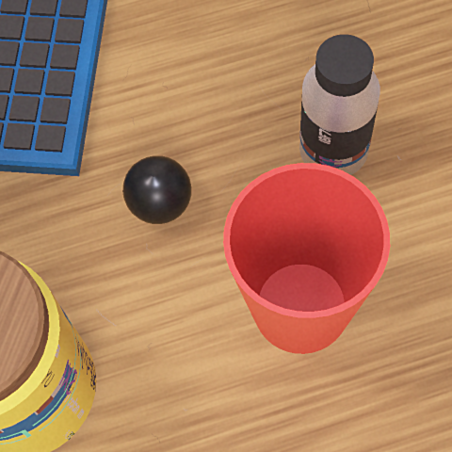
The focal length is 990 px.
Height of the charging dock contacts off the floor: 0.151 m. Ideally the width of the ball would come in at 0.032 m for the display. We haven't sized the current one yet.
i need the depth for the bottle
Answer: Roughly 0.522 m from the viewpoint.
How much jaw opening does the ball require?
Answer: It measures about 0.039 m.
